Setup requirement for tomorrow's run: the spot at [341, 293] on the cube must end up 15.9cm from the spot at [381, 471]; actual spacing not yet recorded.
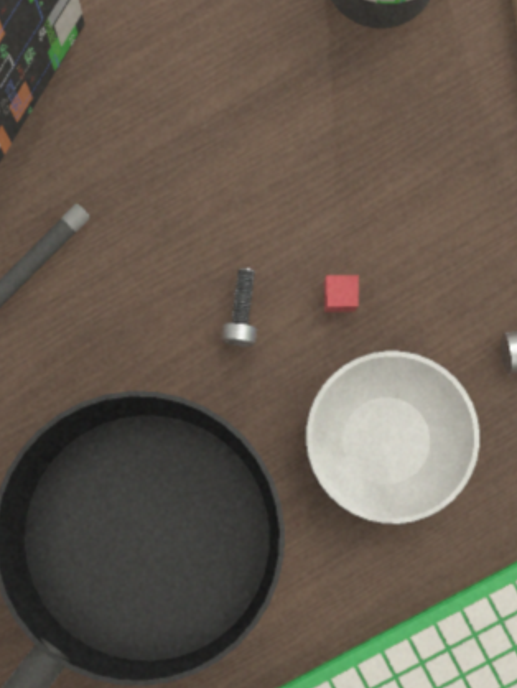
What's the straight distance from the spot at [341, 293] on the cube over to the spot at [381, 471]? 11.8cm.
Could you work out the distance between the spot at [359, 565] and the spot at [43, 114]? 36.5cm.
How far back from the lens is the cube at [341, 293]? 81.6cm.
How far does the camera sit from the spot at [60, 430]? 75.2cm.
